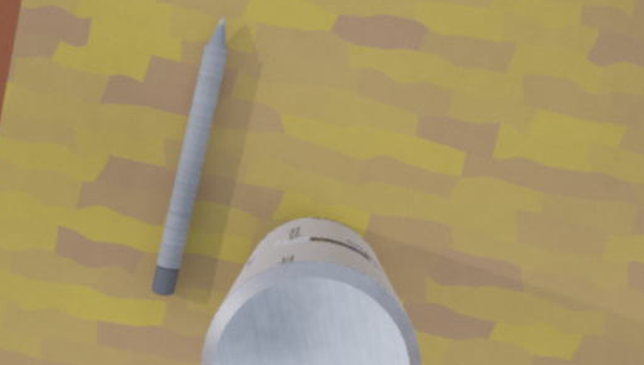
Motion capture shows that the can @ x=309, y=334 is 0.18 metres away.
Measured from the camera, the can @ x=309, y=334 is 0.18 metres away.
